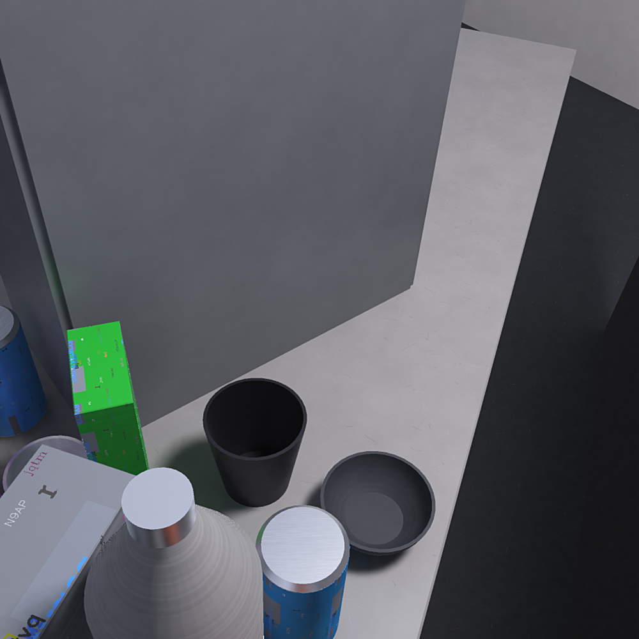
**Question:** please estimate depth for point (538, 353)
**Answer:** 1785 mm

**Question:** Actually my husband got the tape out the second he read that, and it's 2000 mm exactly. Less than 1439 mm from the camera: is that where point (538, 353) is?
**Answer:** No

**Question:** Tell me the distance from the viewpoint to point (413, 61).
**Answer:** 723 mm

